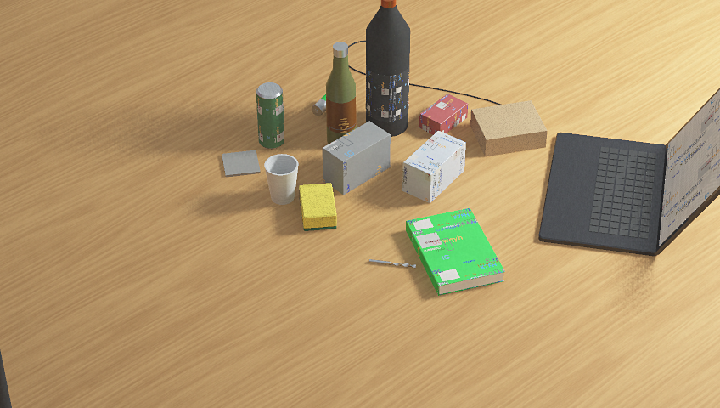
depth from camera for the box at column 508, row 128 333 cm
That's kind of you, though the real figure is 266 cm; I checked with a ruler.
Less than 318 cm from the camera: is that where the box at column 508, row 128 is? yep
